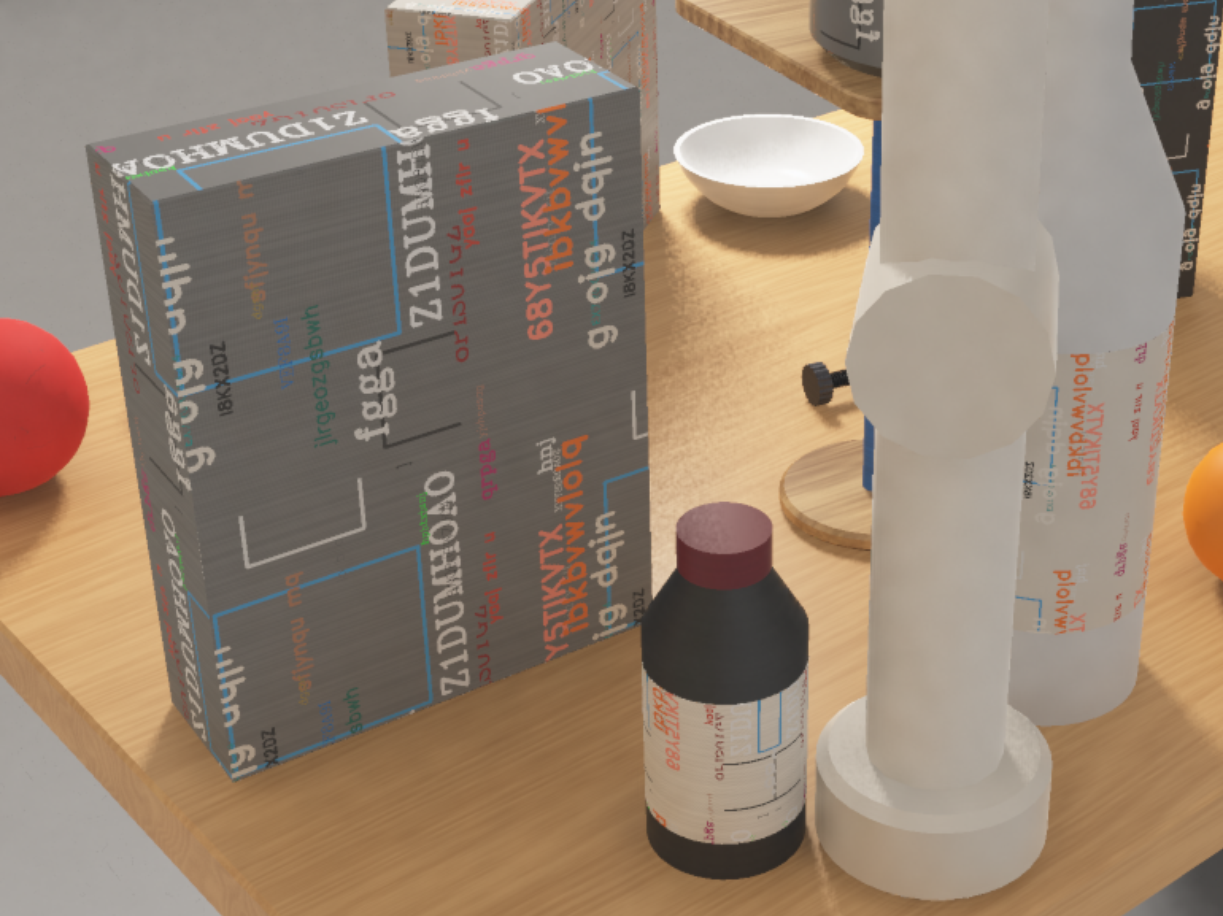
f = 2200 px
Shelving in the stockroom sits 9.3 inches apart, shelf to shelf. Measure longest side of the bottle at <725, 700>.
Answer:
4.9 inches
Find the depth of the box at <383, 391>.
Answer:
28.4 inches
